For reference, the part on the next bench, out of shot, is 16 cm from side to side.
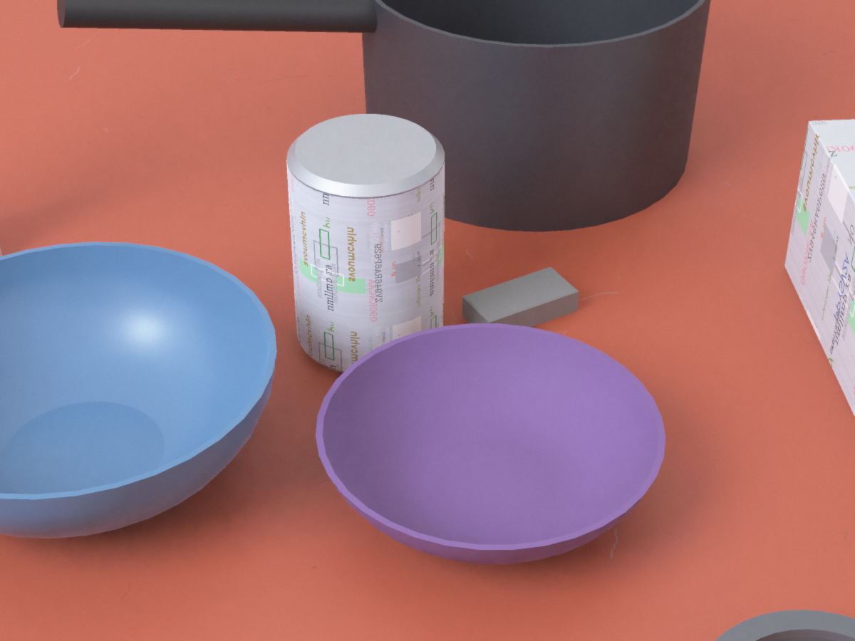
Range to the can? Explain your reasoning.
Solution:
Actual size ≈ 11.2 cm
Edges: (362, 114), (376, 347)
Apparent size = √((376 − 362)² + (347 − 114)²) = 233 px
Focal length ≈ 1560 px
Distance = focal length × actual size / apparent size = 1560 × 11.2 / 233 = 75.0 cm
